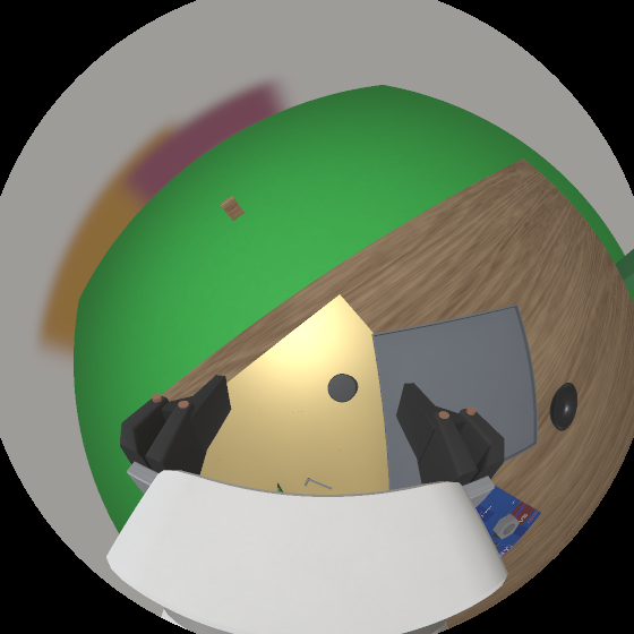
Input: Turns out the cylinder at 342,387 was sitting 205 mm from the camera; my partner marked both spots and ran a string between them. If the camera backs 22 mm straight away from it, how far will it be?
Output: It works out to 227 mm.
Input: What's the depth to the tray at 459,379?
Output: The depth is 212 mm.
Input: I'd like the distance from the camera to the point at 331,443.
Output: Depth: 228 mm.
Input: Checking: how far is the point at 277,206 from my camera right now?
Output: 1445 mm from the camera.
